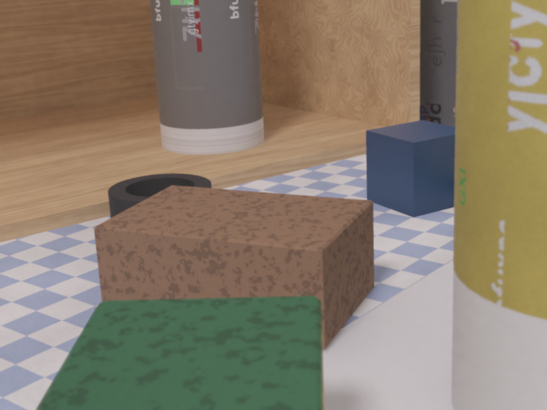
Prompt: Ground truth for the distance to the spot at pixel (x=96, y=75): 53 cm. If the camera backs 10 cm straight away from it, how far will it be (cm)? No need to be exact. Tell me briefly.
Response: Going by the figure you gave, it's 63 cm.

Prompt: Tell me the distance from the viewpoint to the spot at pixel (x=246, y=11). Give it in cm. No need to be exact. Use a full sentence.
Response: Seen from the camera, the spot at pixel (x=246, y=11) lies at a depth of 39 cm.

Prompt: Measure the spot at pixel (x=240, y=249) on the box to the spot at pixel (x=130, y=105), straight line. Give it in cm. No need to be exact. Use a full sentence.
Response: The straight-line distance between the spot at pixel (x=240, y=249) on the box and the spot at pixel (x=130, y=105) is 32 cm.

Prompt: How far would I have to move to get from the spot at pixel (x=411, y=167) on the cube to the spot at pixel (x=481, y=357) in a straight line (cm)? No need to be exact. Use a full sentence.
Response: In the real scene, the spot at pixel (x=411, y=167) on the cube and the spot at pixel (x=481, y=357) are separated by 15 cm, point to point.

